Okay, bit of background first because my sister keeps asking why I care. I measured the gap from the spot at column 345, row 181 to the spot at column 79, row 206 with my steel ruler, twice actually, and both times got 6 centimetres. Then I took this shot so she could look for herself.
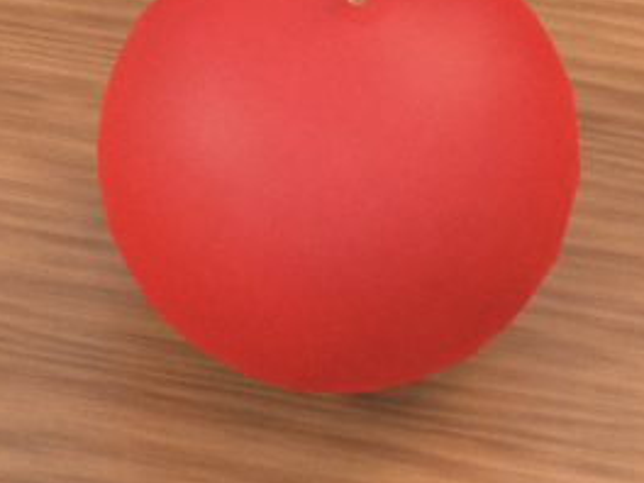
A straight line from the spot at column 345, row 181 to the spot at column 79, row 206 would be 6 centimetres long.
